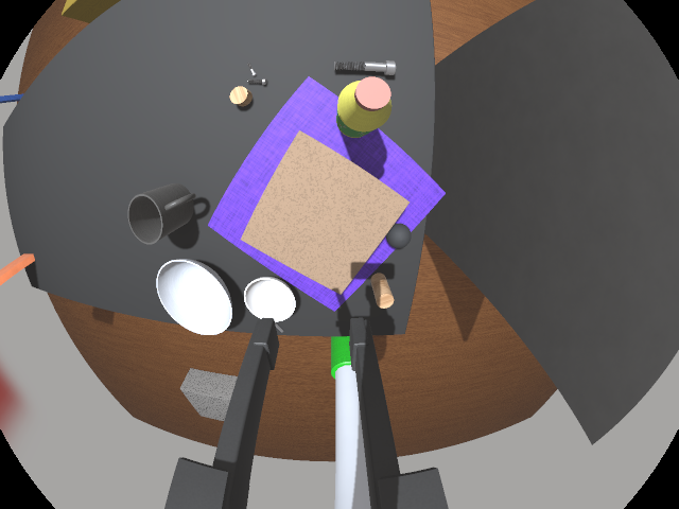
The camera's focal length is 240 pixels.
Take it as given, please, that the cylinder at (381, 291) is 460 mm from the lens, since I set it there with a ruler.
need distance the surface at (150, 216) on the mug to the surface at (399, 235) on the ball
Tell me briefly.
531 mm
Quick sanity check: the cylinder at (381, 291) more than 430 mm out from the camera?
Yes
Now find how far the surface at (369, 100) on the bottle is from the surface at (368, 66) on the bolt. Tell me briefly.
226 mm
